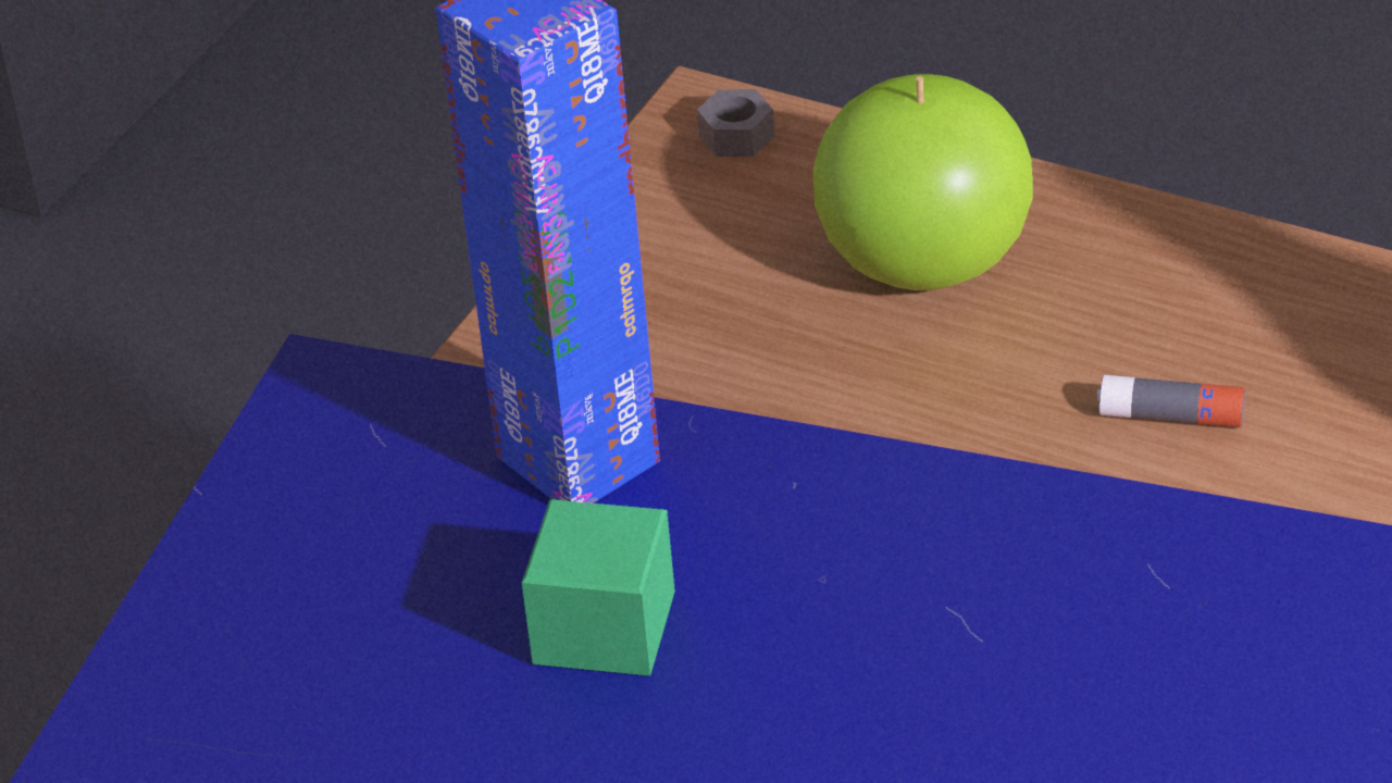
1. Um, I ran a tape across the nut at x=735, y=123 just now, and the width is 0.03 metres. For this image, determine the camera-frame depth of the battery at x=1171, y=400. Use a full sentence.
The battery at x=1171, y=400 has a depth from the camera of 1.34 metres.
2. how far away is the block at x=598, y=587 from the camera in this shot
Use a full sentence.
The block at x=598, y=587 is at a depth of 1.24 metres.
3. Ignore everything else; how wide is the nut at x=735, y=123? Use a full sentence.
The nut at x=735, y=123 measures 0.03 metres across.
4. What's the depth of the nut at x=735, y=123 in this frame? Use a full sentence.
The camera sees the nut at x=735, y=123 at a depth of 1.48 metres.
